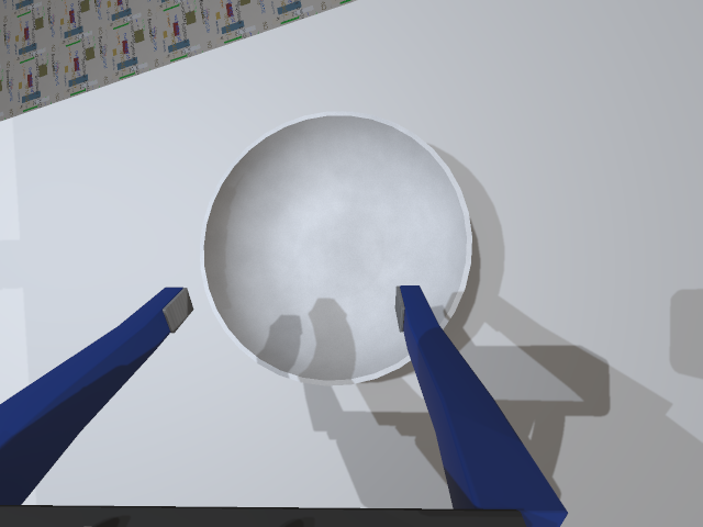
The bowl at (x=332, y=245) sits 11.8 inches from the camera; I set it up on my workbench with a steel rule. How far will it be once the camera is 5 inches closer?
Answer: 6.8 inches
